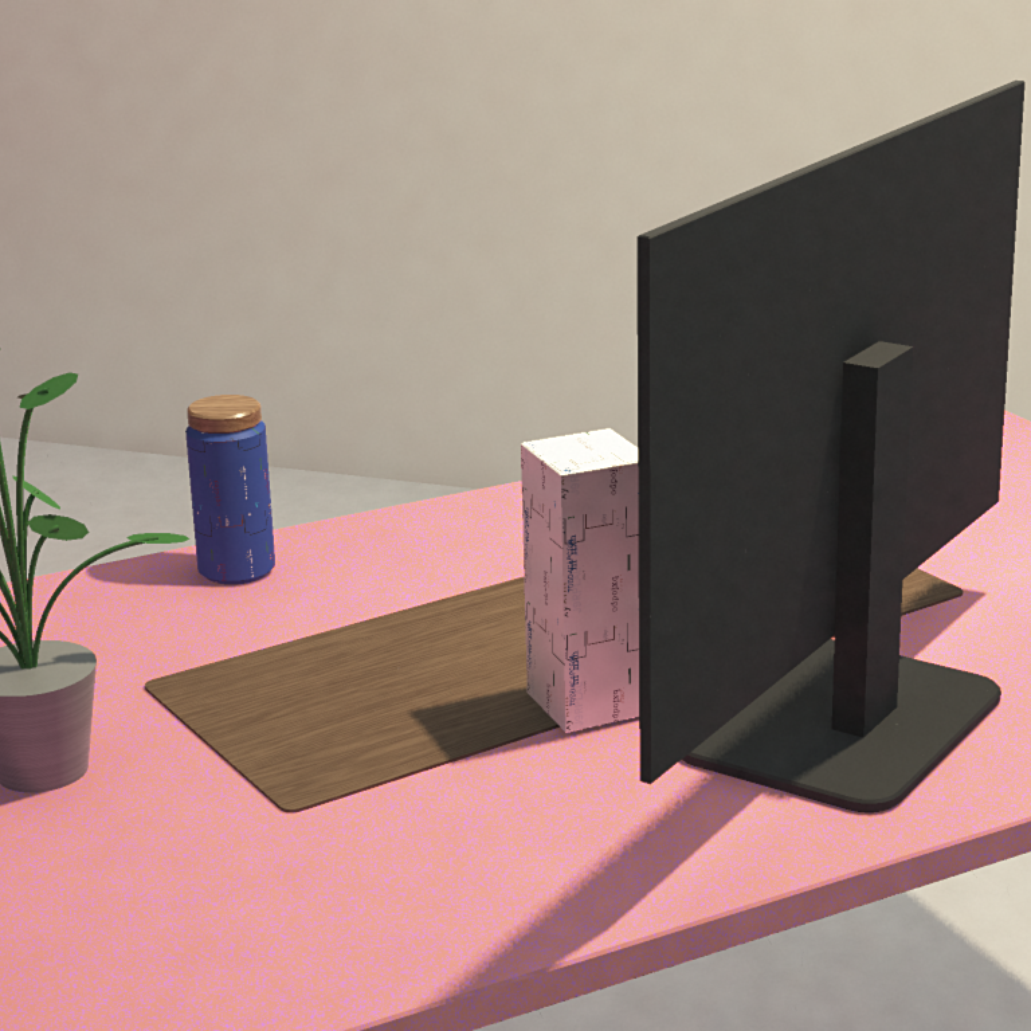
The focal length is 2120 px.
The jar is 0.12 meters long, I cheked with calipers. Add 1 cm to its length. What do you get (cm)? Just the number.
13
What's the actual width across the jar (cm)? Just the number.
5
